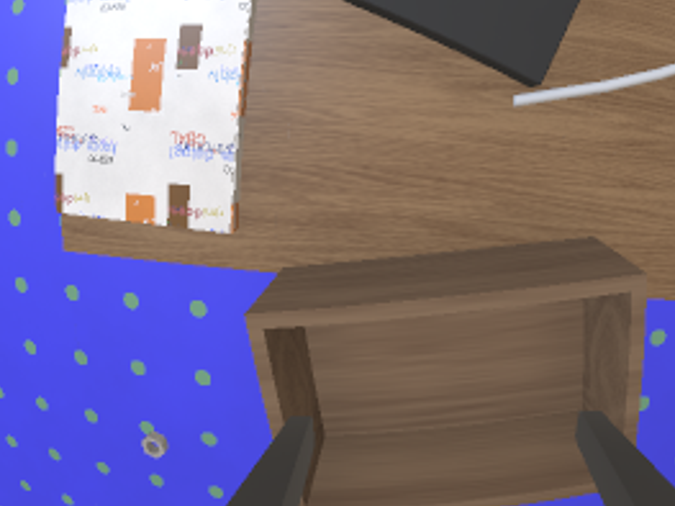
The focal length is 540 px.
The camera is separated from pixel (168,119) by 28.5 centimetres.
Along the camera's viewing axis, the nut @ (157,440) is 34.6 centimetres out.
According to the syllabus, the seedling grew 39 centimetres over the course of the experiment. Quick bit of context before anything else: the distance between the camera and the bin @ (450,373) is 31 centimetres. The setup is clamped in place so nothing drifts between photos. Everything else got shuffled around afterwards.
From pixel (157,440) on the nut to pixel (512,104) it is 31.4 centimetres.
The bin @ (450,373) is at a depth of 31 centimetres.
